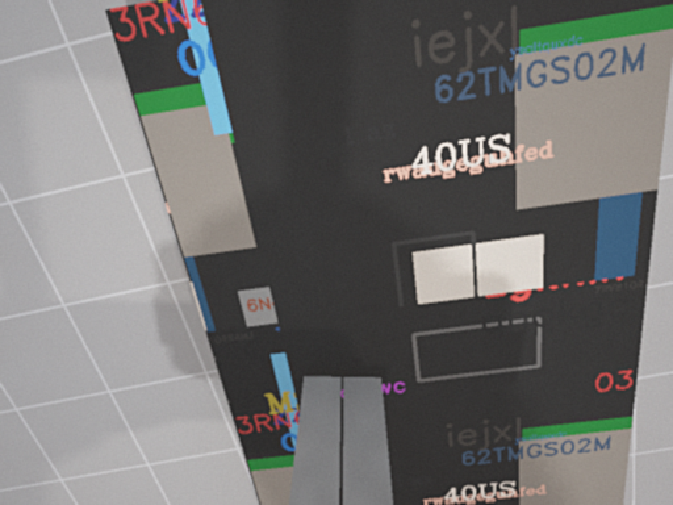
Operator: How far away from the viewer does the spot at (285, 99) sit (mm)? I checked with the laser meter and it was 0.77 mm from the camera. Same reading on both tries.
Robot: Roughly 125 mm. The 0.77 mm figure must have the wrong number or unit.
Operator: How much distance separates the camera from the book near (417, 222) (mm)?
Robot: It's roughly 138 mm from the lens.
